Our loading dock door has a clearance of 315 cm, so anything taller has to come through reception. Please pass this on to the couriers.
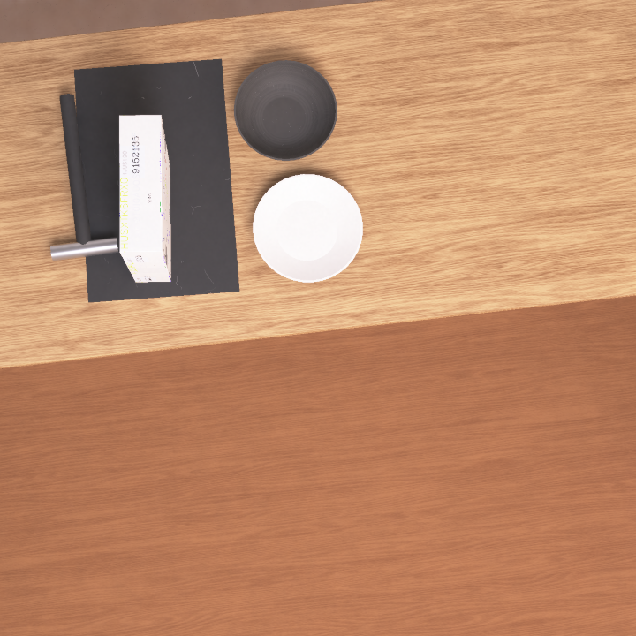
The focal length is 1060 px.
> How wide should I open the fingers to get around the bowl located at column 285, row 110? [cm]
17 cm
